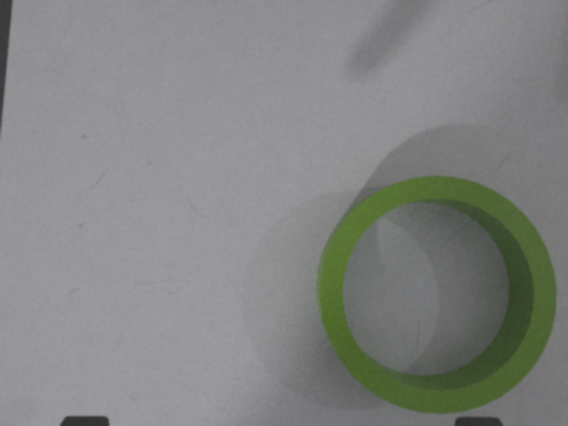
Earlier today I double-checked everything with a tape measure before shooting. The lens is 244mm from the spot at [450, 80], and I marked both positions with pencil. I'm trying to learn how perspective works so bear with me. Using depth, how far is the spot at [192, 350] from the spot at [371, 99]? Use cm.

13.6 cm.

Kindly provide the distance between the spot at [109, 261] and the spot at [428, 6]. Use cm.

18.2 cm.

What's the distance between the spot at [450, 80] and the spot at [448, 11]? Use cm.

3.2 cm.

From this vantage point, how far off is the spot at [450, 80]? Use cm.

24.4 cm.

